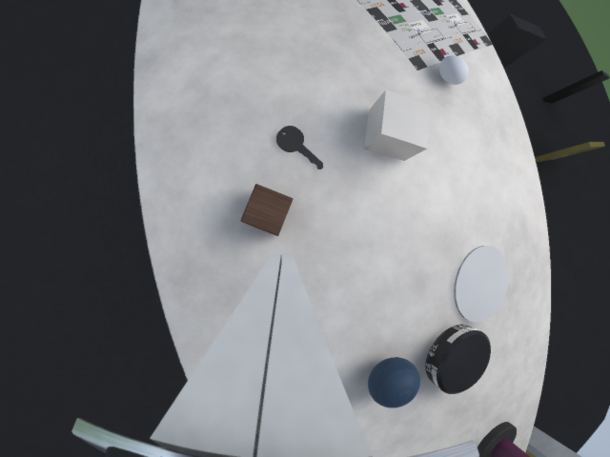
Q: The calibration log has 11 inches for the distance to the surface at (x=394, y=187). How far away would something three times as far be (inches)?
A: 33
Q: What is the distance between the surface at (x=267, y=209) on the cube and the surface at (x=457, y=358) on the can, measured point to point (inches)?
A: 10.2
